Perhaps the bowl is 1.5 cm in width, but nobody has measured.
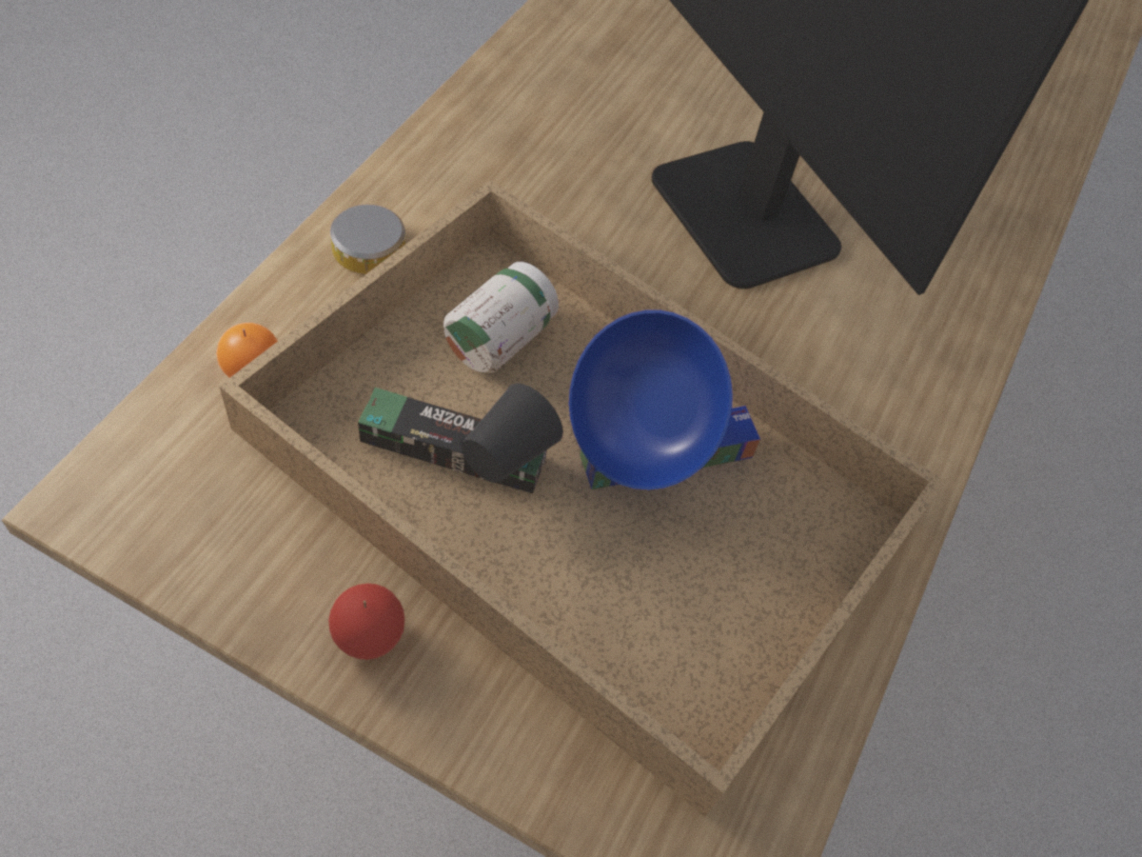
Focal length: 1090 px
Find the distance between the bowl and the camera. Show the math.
True span ≈ 16.7 cm
Edge pixels: (569, 399), (732, 399)
Apparent span = 732 − 569 = 163 px
Depth = focal length × true span / apparent span = 1090 × 16.7 / 163 = 111.7 cm
